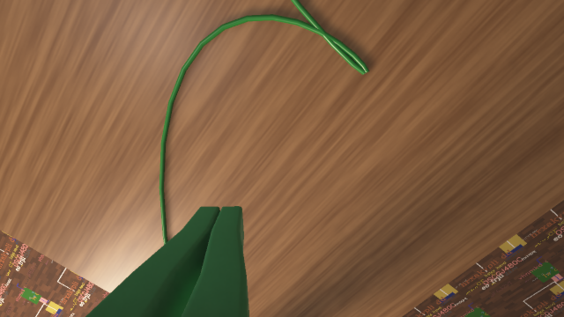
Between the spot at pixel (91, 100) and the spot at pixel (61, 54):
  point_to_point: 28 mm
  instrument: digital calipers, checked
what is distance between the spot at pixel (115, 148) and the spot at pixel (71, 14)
Straight line: 75 mm.

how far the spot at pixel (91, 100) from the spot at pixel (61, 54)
Straight line: 28 mm.

